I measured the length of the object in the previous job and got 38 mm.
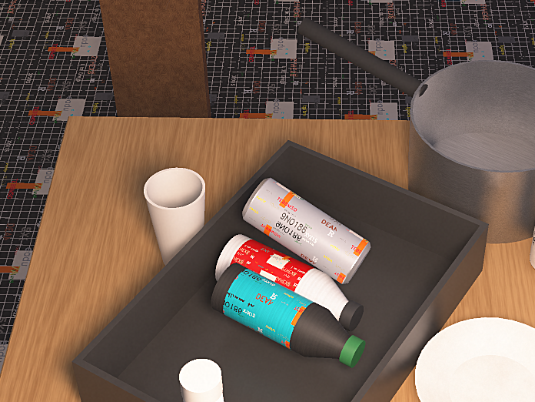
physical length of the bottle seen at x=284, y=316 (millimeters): 165
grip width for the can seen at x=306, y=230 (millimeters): 51
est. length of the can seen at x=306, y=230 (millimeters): 135
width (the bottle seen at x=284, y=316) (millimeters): 53
